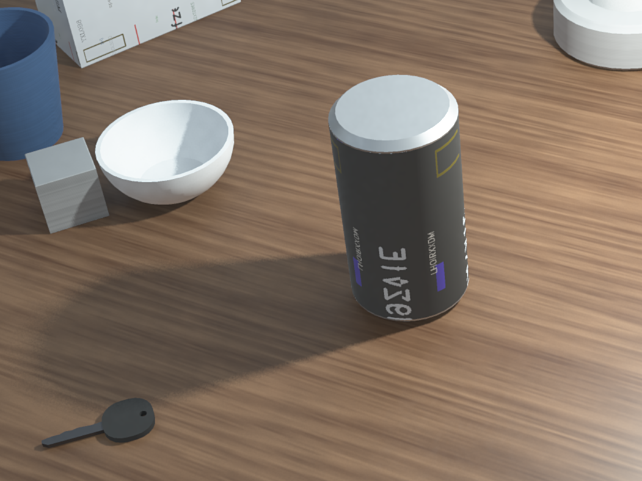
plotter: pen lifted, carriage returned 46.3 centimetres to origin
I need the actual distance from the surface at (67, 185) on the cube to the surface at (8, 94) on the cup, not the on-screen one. approximately 8.5 centimetres
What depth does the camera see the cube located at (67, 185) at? approximately 79.5 centimetres
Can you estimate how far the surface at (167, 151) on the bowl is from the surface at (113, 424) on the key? approximately 23.3 centimetres
